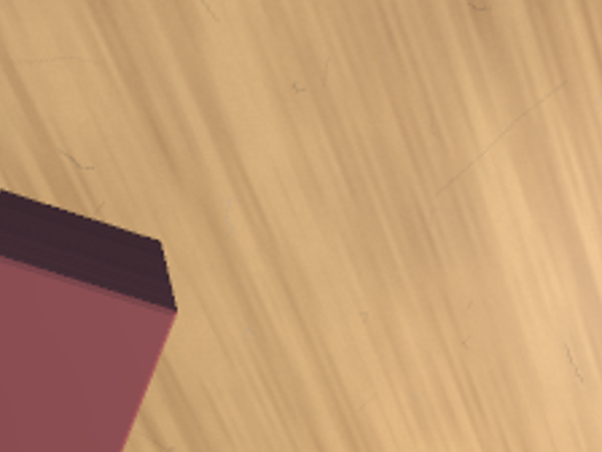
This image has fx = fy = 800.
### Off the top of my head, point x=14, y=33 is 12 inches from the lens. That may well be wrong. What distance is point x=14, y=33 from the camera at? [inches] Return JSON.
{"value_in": 6}

